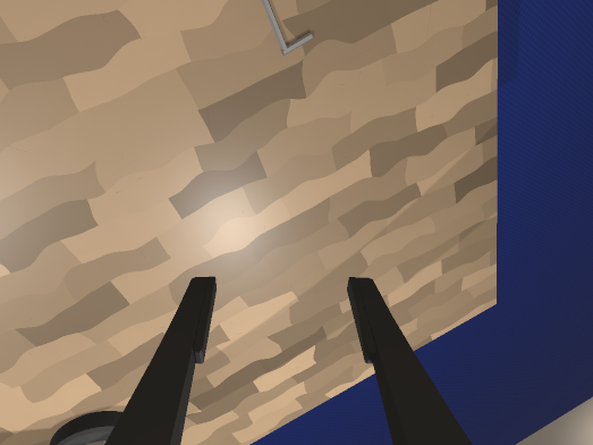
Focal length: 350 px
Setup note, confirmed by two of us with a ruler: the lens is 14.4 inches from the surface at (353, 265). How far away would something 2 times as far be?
28.8 inches
